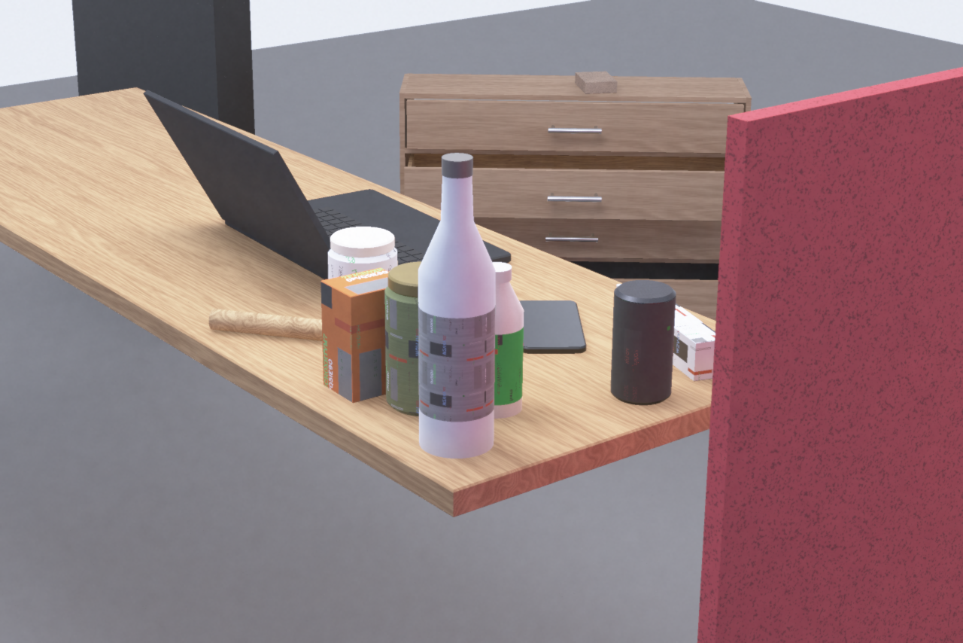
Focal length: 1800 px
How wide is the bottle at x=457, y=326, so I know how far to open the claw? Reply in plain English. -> Close to 0.07 metres.
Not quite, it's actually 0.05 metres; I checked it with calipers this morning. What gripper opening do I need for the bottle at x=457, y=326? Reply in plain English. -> I'll go with the given 0.05 metres.
